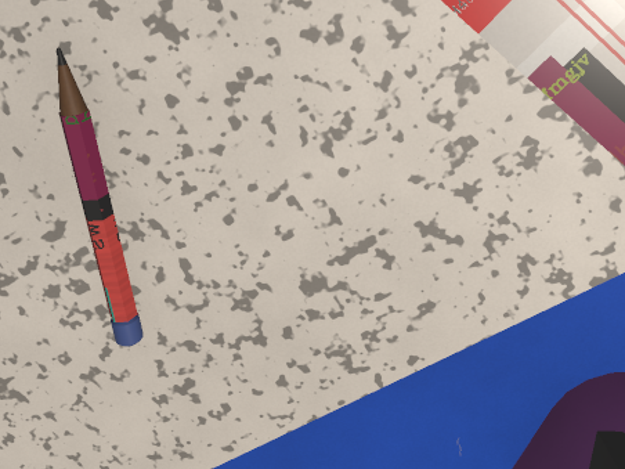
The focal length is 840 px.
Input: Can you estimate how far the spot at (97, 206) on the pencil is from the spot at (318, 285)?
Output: 6.8 centimeters.
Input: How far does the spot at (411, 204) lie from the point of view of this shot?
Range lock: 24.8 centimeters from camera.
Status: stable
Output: 24.8 centimeters.
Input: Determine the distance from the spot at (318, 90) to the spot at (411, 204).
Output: 4.4 centimeters.
